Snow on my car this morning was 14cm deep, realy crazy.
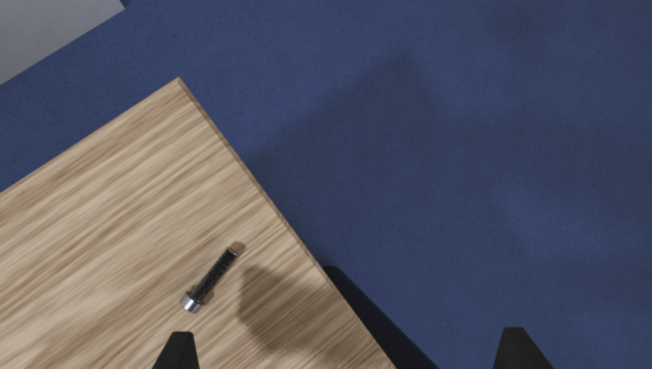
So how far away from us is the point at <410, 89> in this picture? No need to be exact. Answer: 97cm
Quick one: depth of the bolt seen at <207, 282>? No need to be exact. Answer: 17cm
